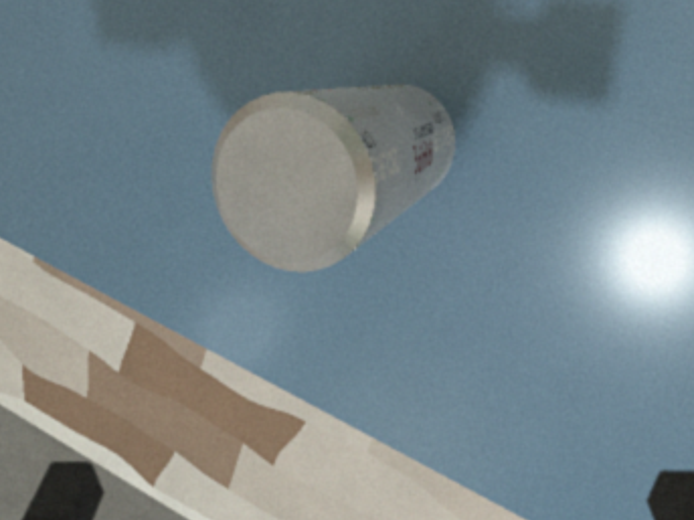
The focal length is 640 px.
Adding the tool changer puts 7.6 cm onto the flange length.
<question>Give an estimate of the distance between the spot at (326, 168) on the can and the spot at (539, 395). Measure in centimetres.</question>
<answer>19.7</answer>
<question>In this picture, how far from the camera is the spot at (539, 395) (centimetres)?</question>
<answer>31.9</answer>
